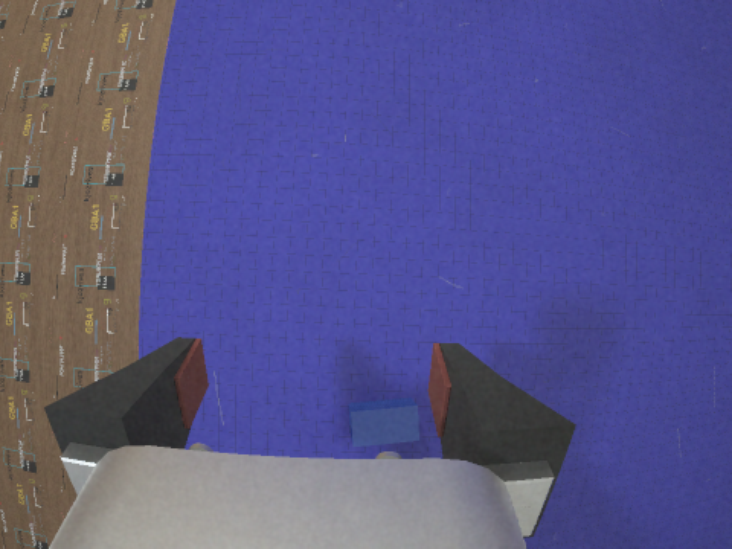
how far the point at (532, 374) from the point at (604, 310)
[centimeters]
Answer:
6.2 cm.
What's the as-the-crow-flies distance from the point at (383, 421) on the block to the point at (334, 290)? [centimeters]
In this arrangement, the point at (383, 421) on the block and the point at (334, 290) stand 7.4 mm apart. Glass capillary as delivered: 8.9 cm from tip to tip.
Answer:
It looks closer to 7.4 cm, so I'd double-check that 7.4 mm.
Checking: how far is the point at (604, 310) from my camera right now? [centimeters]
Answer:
27.4 cm.
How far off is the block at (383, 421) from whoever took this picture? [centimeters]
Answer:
23.8 cm.
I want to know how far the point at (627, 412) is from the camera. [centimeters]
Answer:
27.4 cm.
